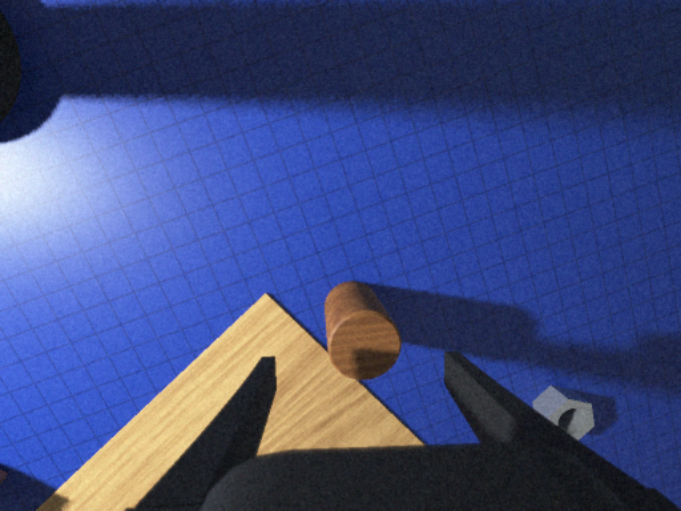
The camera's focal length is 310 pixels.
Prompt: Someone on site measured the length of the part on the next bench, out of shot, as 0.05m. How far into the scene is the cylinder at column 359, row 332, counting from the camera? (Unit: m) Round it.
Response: 0.15m

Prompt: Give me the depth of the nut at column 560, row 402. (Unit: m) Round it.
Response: 0.22m

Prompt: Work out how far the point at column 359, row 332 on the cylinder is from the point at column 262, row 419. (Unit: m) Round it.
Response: 0.06m

